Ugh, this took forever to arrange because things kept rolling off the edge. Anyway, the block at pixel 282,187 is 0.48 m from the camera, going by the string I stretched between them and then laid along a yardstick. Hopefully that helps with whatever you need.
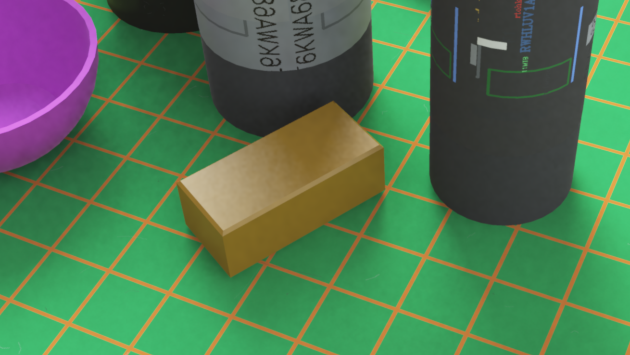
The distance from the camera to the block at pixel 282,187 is 0.48 m.
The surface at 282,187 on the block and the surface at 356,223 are 0.043 m apart.
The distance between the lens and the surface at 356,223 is 0.503 m.
